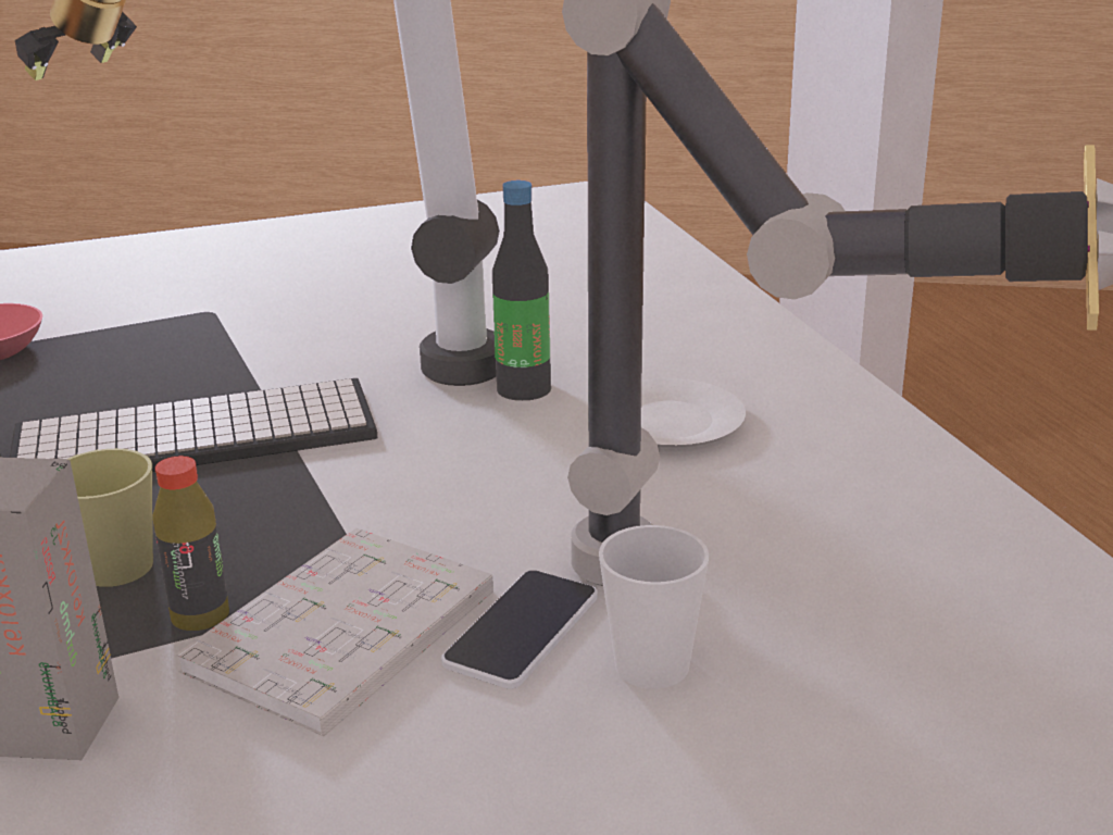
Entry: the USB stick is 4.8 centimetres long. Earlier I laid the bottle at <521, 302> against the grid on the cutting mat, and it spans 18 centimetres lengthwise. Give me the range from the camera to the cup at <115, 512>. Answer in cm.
84.7 centimetres
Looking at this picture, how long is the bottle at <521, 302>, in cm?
18 centimetres
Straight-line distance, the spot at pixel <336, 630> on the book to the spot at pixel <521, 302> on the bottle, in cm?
35.8 centimetres
